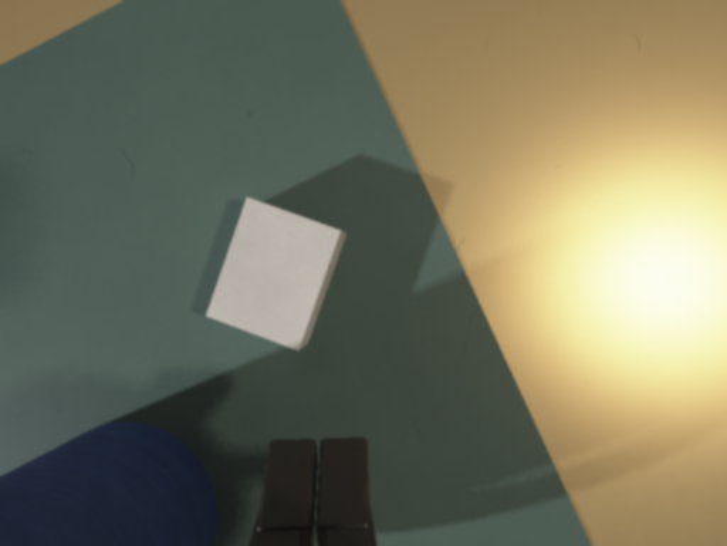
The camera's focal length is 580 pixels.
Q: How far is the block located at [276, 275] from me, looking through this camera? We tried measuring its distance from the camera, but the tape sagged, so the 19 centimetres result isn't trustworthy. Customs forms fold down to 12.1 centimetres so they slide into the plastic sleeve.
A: 21.3 centimetres.
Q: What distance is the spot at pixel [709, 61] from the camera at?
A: 21.9 centimetres.
